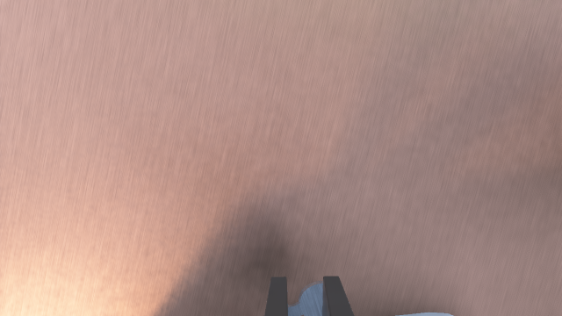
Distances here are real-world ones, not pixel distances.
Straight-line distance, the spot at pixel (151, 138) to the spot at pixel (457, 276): 174 mm.
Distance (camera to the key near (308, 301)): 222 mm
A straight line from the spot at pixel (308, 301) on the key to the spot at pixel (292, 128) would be 95 mm long.
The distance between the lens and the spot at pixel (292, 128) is 212 mm.
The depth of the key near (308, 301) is 222 mm.
